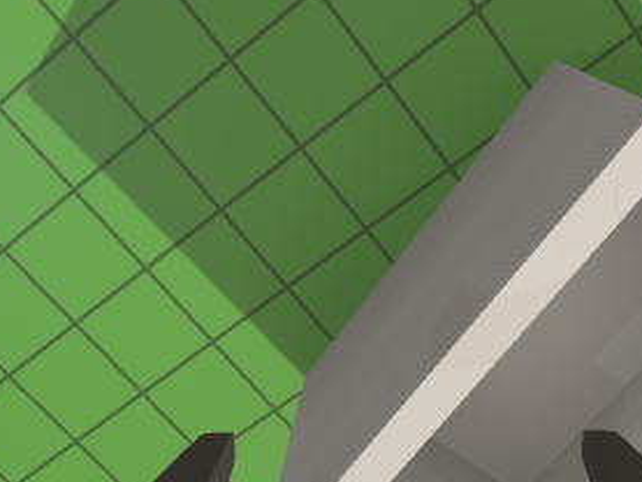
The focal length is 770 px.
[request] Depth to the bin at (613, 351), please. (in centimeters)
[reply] 19.7
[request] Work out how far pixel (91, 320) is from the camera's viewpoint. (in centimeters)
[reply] 21.2
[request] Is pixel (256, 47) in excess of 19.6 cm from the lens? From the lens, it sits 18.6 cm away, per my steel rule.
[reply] no
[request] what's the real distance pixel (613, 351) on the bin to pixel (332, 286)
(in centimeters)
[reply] 7.6
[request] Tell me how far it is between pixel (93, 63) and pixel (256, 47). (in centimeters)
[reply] 3.9
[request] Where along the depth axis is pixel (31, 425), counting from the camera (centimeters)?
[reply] 22.4
